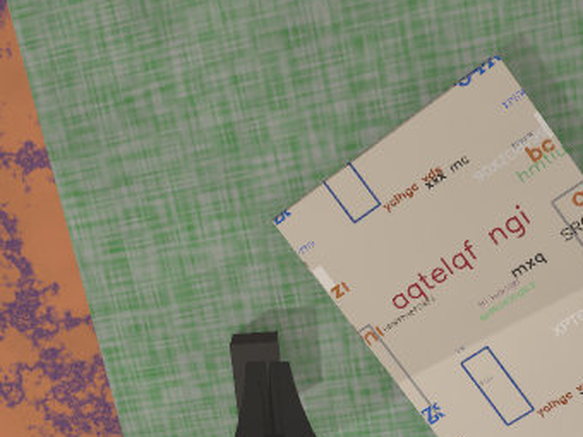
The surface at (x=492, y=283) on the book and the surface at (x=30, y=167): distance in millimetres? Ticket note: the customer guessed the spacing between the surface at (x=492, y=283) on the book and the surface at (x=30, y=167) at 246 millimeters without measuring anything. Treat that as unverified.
About 294 millimeters.
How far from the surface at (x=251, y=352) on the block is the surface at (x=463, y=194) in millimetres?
About 157 millimeters.
